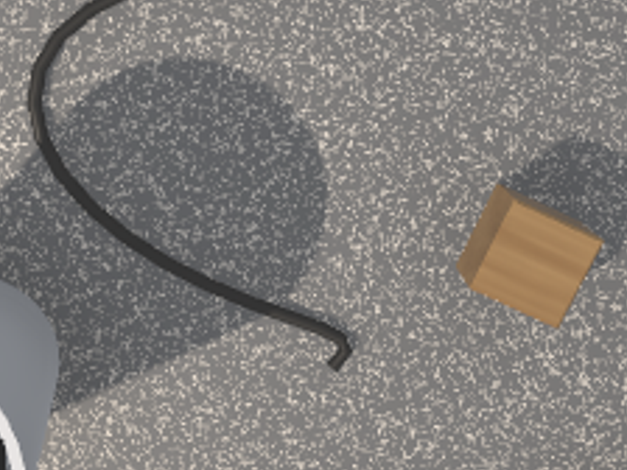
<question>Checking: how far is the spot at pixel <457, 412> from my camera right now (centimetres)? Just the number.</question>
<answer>36</answer>
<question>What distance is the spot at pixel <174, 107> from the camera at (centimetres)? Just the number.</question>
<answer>34</answer>
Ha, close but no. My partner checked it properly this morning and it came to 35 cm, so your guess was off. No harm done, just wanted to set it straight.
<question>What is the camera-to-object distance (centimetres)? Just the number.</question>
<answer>35</answer>
